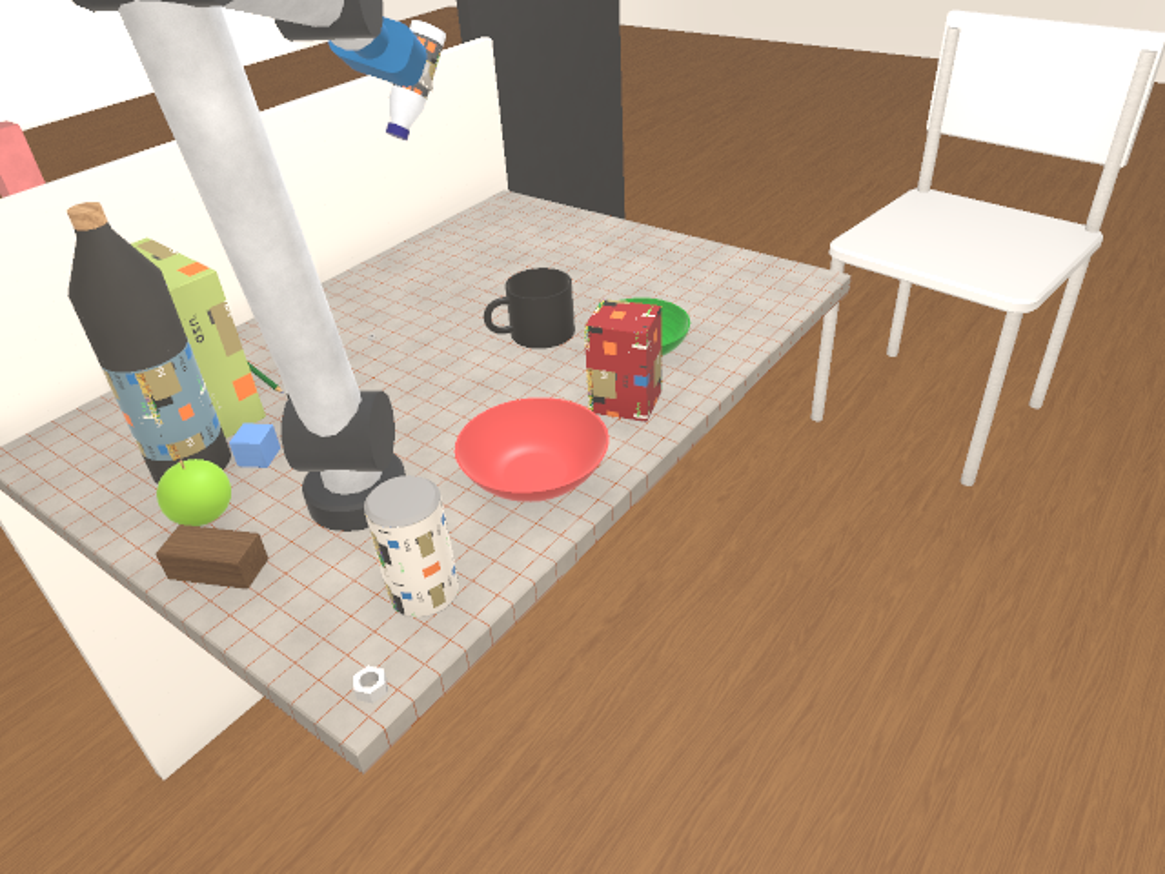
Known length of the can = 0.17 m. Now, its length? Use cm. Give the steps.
Actual size ~ 17.0 cm (as stated)
There's nothing to calculate: the length is 17.0 cm.
